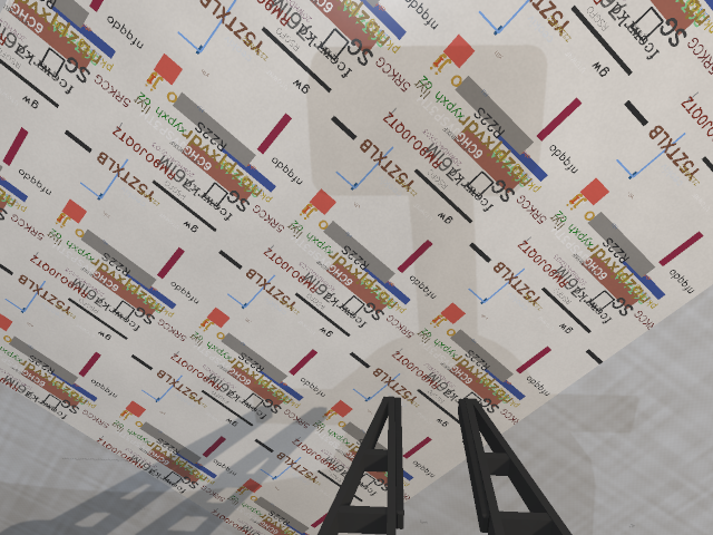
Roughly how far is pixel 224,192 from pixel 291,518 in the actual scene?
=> 14.6 centimetres.
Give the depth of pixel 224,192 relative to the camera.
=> 15.8 centimetres.
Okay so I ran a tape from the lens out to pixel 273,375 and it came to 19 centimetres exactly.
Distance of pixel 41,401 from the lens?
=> 20.4 centimetres.
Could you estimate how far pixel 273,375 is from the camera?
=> 19 centimetres.
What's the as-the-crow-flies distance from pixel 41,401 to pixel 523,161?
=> 20.4 centimetres.
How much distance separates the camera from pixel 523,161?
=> 15 centimetres.
